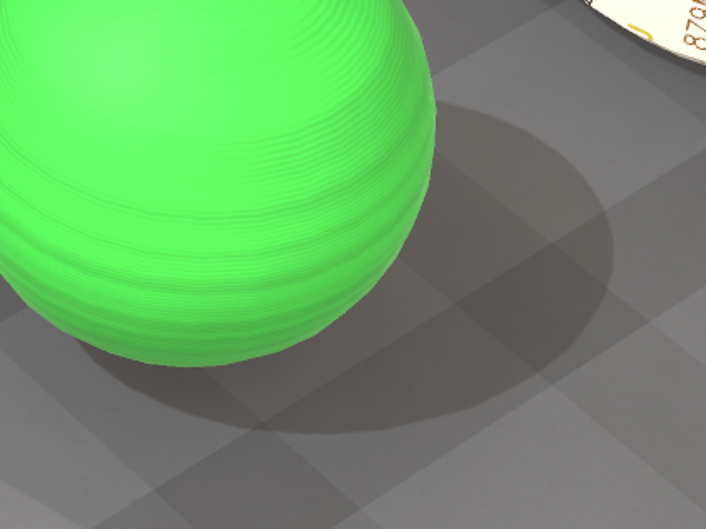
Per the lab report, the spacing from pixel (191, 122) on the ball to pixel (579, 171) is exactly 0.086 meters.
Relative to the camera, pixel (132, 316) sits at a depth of 0.404 meters.
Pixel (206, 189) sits 0.393 meters from the camera.
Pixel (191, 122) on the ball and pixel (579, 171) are 0.086 meters apart.
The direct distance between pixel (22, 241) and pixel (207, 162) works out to 0.026 meters.
